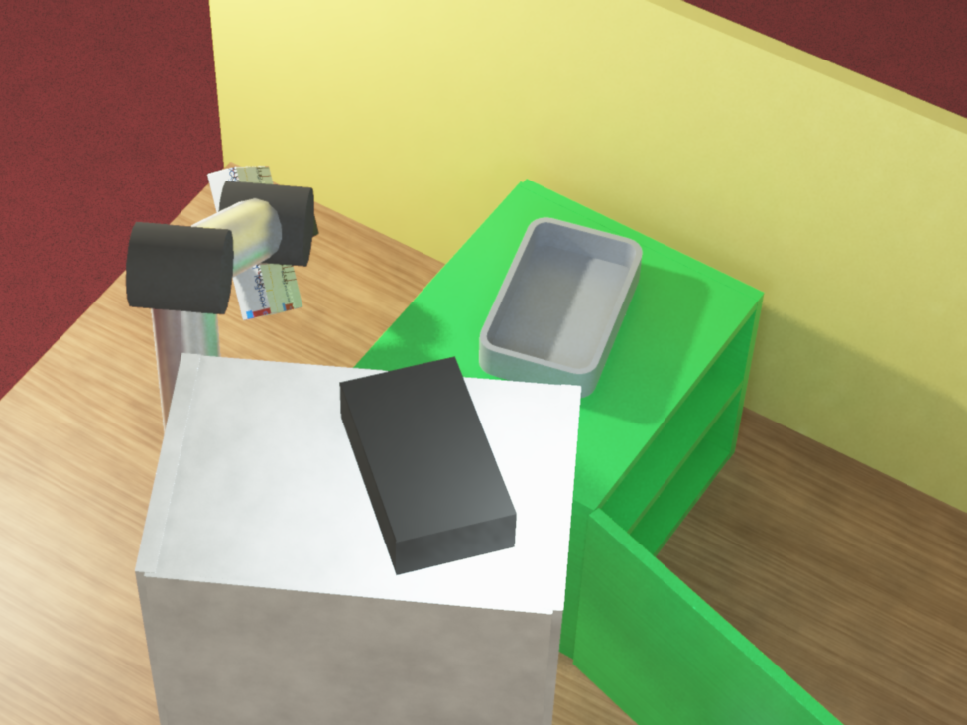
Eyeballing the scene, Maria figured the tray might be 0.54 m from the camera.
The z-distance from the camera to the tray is 2.5 m.
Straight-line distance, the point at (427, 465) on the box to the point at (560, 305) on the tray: 0.82 m.
